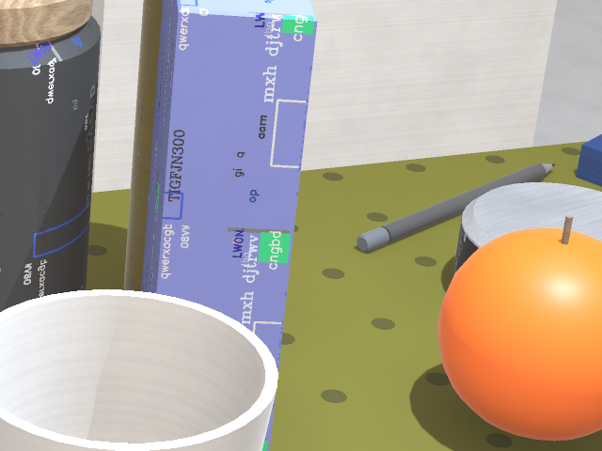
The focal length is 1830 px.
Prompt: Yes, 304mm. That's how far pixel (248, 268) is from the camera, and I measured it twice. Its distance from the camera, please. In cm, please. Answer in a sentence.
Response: Pixel (248, 268) is at a depth of 30.4 centimetres.

